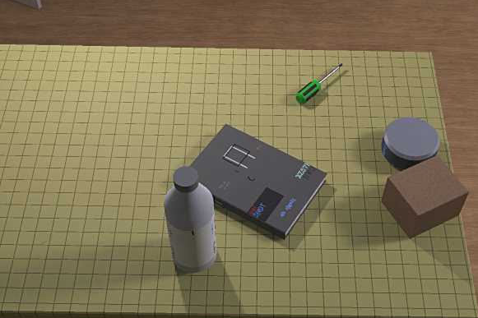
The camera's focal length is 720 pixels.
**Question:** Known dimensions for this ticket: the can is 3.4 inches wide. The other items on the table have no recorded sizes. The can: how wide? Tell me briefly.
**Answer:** The stated value is 3.4 inches.

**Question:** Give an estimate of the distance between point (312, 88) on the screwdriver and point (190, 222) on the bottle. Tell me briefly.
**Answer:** 14.9 inches

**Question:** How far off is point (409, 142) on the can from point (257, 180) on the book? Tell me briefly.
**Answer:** It comes to 9.2 inches.

